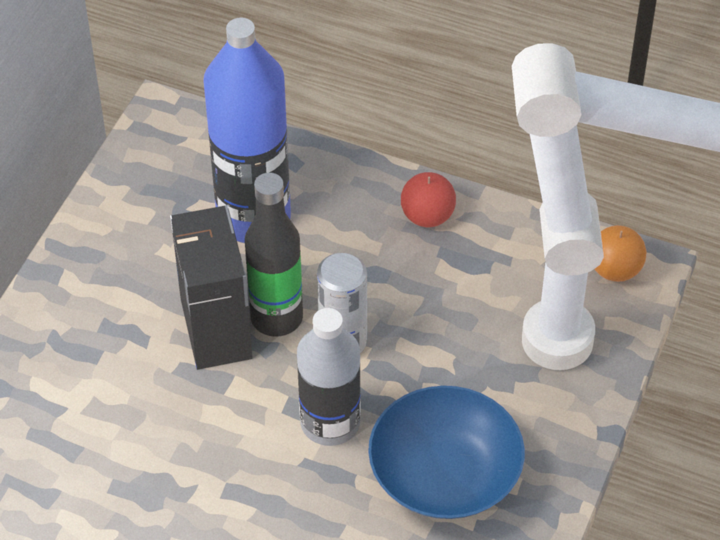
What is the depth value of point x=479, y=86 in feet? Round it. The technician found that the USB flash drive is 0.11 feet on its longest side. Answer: Roughly 12 feet
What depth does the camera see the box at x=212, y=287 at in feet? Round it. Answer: Roughly 7 feet
